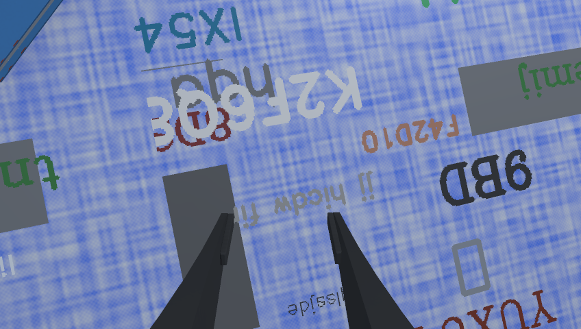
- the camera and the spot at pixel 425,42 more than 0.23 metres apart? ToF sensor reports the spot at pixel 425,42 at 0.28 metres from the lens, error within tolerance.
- yes
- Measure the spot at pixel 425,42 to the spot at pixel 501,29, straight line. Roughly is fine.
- 0.05 metres
